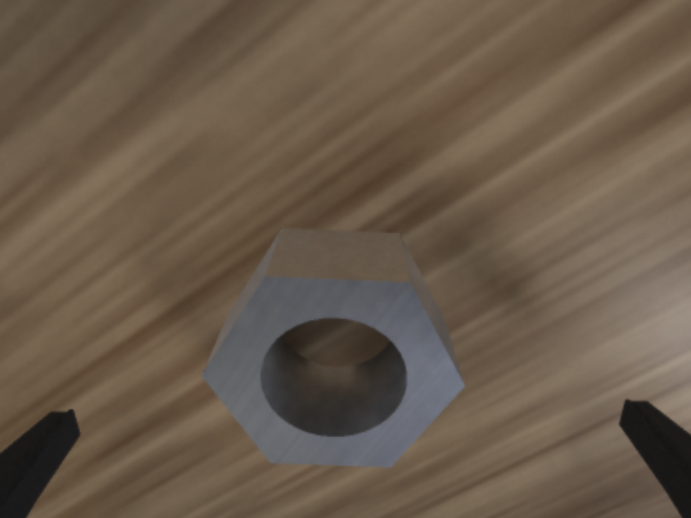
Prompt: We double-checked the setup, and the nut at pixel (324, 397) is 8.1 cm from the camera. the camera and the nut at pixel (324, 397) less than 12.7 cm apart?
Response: Yes.

